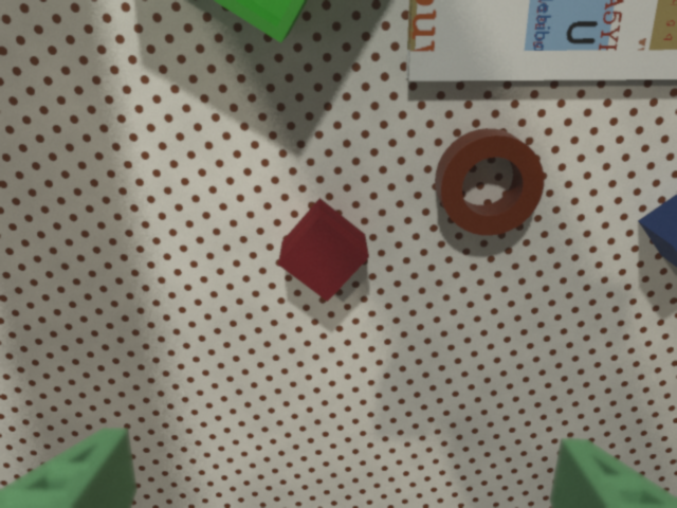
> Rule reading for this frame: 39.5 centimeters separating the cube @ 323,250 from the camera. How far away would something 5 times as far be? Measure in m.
1.975m
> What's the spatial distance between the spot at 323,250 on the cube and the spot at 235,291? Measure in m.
about 0.092m
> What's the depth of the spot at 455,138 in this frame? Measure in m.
about 0.411m
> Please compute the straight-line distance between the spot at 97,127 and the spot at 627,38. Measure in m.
about 0.339m
